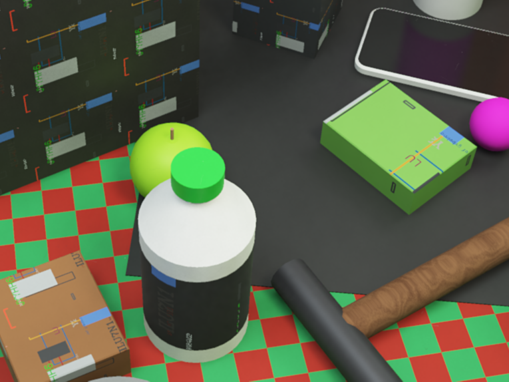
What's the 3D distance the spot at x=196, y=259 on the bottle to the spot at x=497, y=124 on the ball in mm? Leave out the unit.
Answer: 289
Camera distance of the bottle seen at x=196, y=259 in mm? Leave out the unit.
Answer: 615
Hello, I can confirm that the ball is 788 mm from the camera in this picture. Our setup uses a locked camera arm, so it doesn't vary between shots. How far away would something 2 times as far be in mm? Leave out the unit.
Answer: 1576
